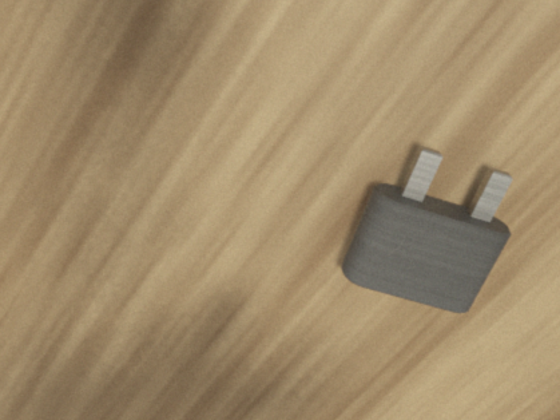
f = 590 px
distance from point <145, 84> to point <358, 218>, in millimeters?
76

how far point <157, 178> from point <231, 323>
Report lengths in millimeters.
58

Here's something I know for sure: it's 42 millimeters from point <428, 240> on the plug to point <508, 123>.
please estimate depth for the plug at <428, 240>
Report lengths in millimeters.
177

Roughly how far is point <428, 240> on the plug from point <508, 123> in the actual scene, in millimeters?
42

